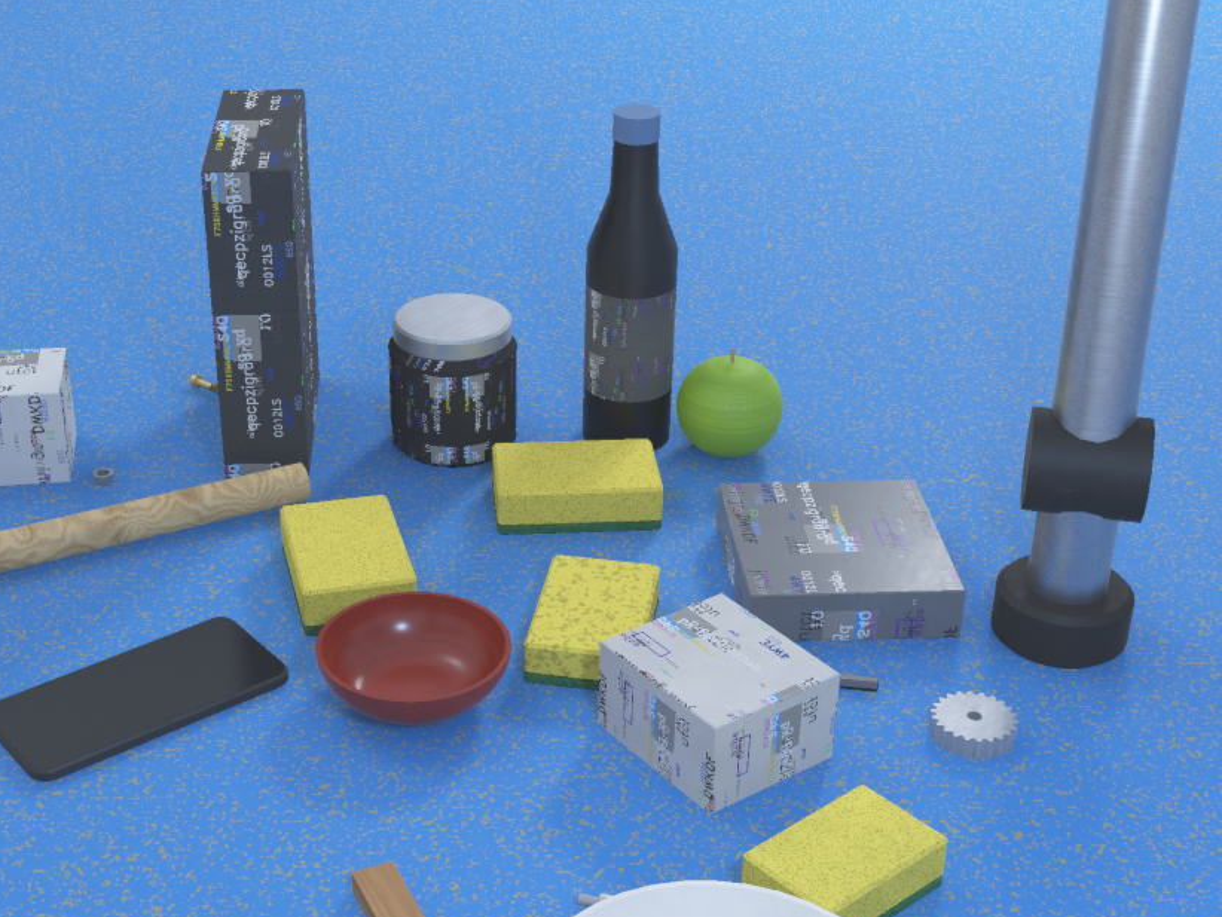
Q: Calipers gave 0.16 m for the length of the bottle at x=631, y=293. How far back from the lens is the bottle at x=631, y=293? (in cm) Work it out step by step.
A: Actual span = 16.0 cm (from the question)
Edge pixels: (627, 438), (635, 104)
Span in the image = √((635 - 627)² + (438 - 104)²) = 334 px
Focal length ≈ 1990 px
Distance from the camera = focal length × actual span / span in the image = 1990 × 16.0 / 334 = 95.3 cm
